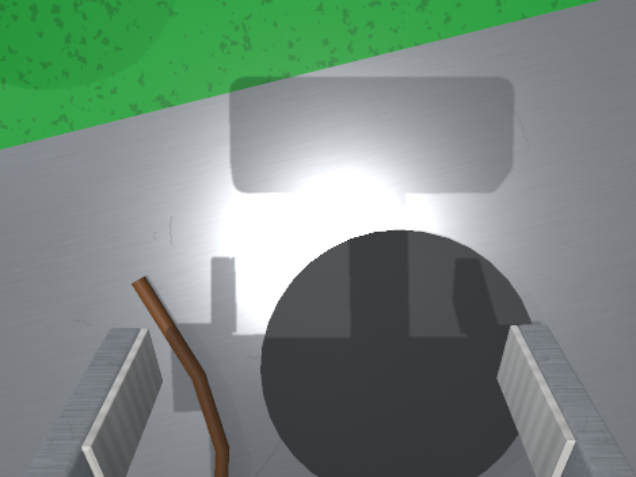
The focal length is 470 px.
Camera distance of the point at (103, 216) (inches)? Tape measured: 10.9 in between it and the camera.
10.9 in.
